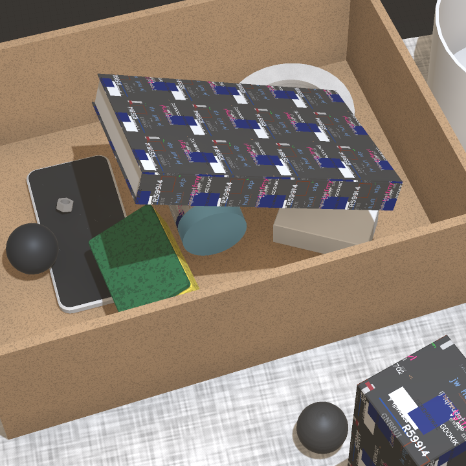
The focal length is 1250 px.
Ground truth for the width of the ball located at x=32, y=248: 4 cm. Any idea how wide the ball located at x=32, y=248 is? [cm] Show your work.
True span = 4.0 cm (given)
No estimate is needed, so the answer is 4.0 cm.
